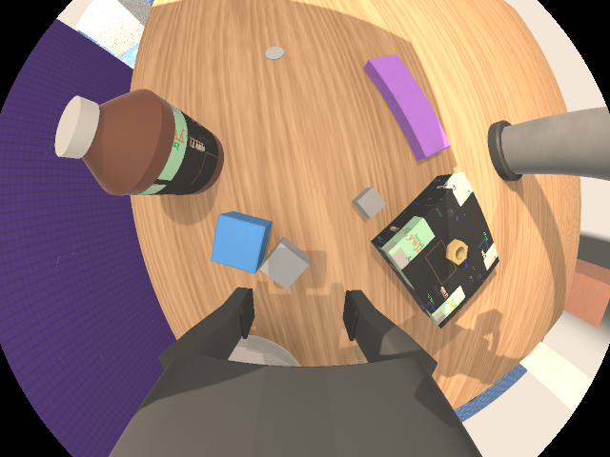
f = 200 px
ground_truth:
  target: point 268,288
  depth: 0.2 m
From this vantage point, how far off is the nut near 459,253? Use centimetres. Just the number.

14.8

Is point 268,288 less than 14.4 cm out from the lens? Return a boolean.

false

